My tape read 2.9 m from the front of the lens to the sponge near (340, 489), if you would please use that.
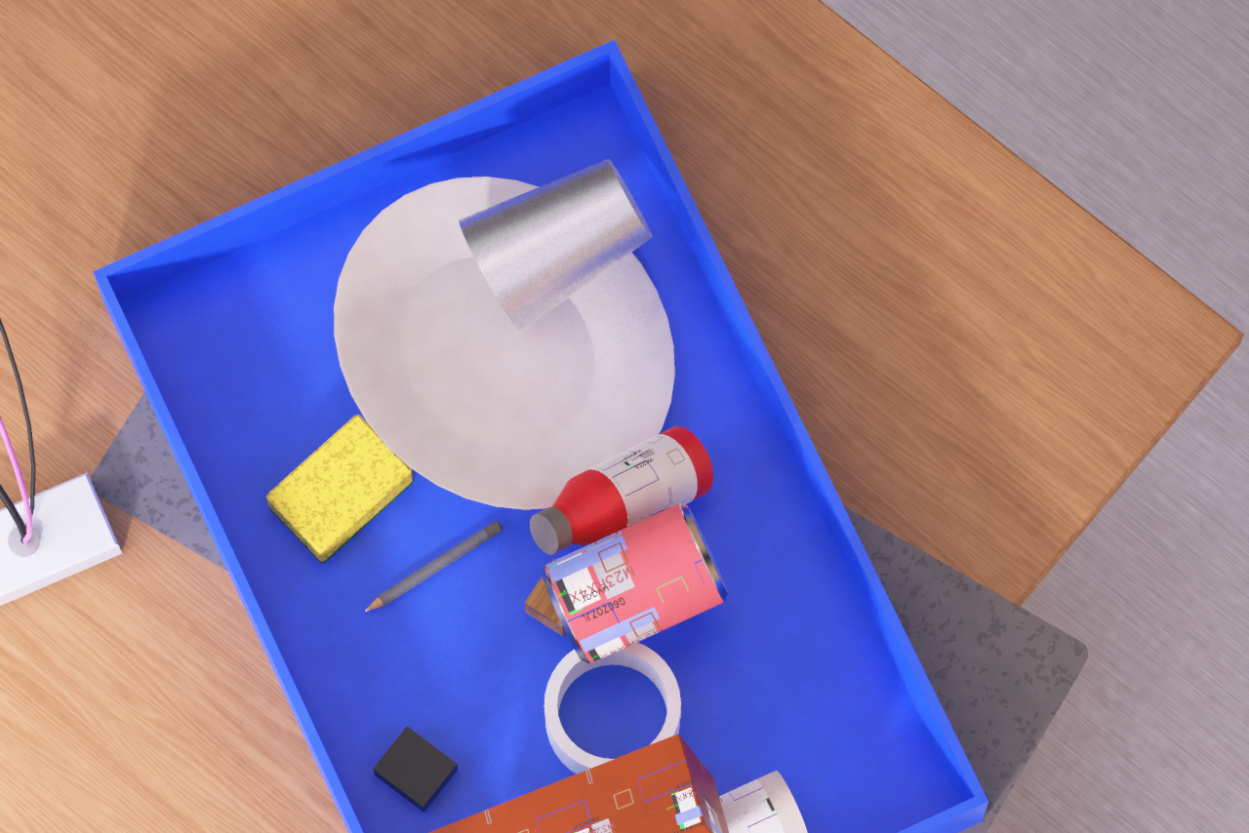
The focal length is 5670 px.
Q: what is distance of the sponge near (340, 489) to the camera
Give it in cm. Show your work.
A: Depth = 290.0 cm (given)
No estimate is needed, so the answer is 290.0 cm.
